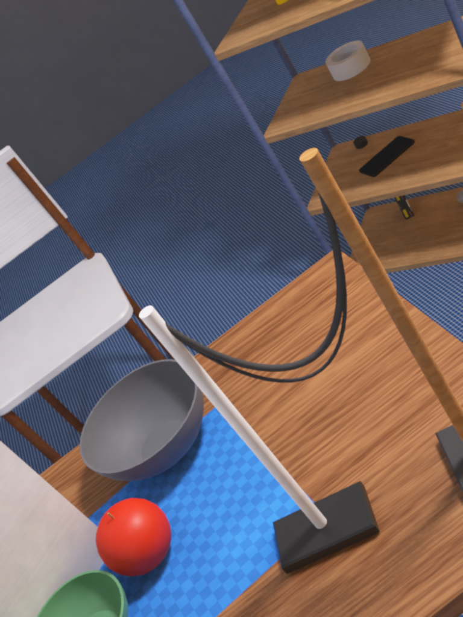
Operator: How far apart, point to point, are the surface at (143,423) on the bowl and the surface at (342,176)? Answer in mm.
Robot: 1350
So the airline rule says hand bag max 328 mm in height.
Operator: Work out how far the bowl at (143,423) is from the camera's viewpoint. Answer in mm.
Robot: 1057
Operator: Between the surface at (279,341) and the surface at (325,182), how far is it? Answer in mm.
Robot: 508
